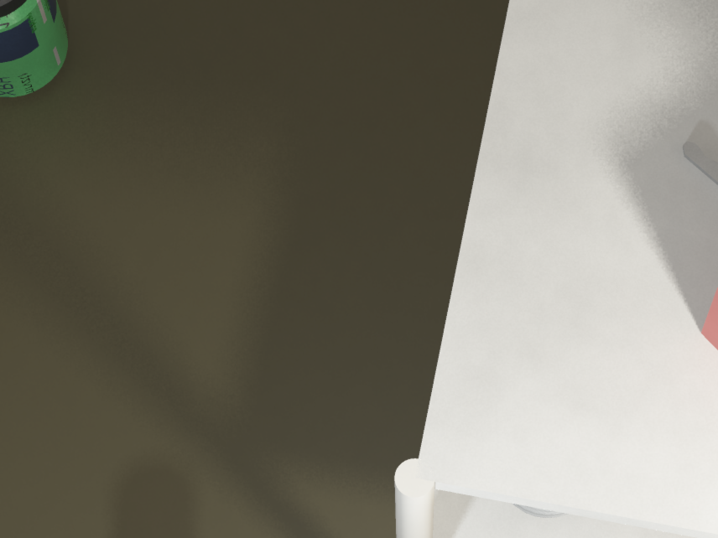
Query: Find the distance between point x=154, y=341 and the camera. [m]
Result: 1.193
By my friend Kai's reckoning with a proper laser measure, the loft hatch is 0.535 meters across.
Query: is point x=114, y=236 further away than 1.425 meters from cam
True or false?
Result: false
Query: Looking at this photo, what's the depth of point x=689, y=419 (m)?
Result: 0.845
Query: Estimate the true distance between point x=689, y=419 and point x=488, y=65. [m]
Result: 0.433
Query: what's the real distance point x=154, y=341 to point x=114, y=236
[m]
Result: 0.061
